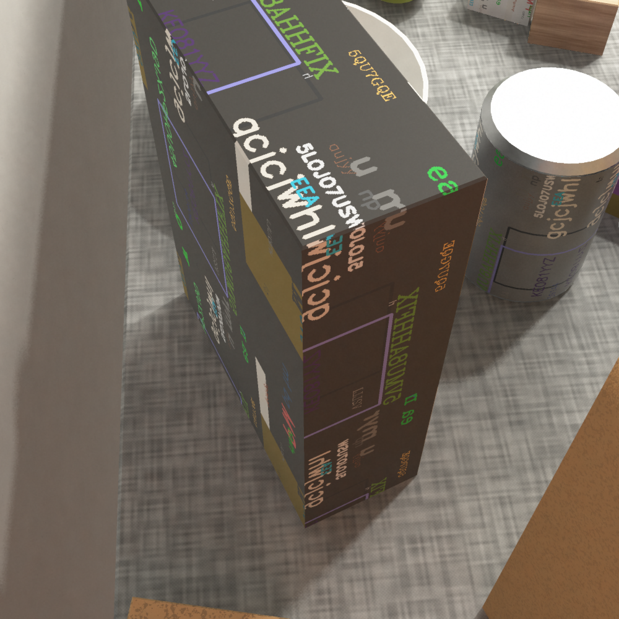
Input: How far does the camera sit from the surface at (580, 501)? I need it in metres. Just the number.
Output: 0.275
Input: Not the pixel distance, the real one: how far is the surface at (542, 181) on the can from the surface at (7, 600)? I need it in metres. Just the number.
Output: 0.45
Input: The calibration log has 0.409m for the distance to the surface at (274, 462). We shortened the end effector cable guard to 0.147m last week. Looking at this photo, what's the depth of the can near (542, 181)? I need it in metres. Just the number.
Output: 0.392
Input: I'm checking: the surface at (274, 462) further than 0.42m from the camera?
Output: No
